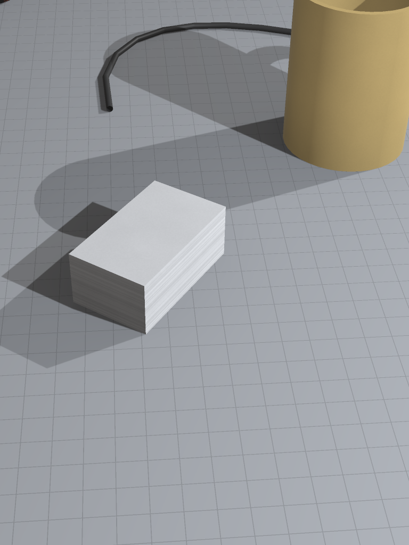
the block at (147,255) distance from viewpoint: 0.403 metres.
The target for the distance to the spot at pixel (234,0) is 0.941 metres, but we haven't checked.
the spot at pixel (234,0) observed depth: 0.671 metres.
